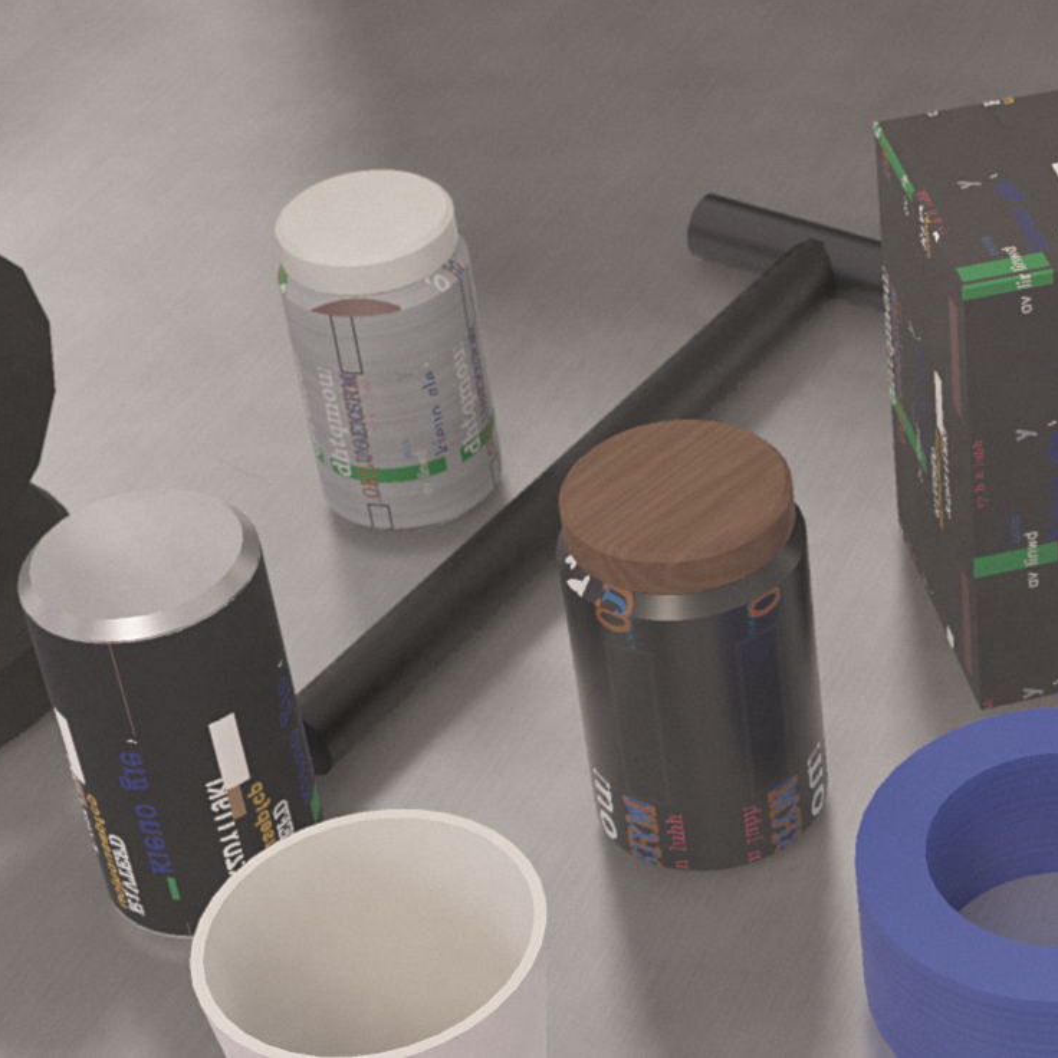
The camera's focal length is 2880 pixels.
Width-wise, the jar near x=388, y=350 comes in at 0.062 meters.
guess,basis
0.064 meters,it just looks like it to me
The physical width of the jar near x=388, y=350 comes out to 0.062 meters.
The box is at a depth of 0.845 meters.
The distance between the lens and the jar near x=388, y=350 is 0.947 meters.
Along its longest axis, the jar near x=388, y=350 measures 0.123 meters.
